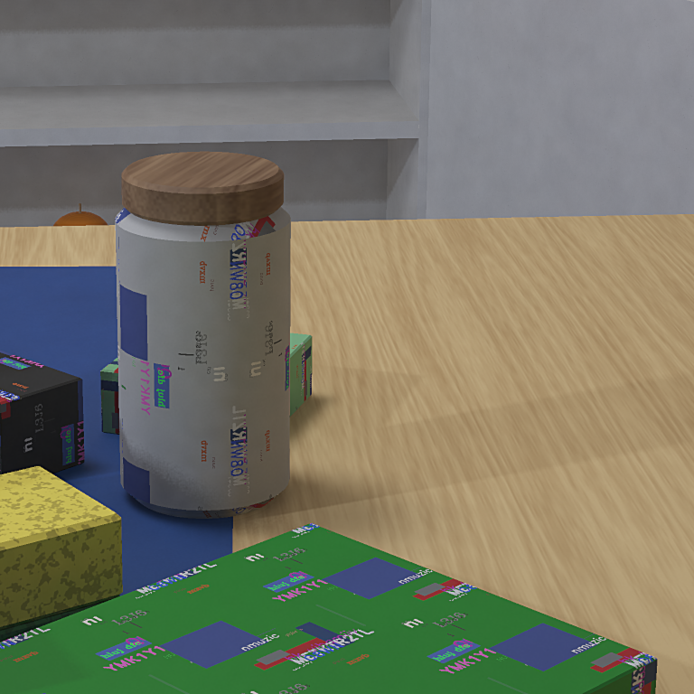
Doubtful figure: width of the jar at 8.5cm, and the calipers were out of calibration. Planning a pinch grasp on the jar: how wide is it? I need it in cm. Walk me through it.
Distance ≈ 88.0 cm
Opposite edges: (117, 335), (289, 335)
Apparent size = 289 - 117 = 172 px
Focal length ≈ 2230 px
Actual size = distance * apparent size / focal length = 88.0 * 172 / 2230 = 6.8 cm
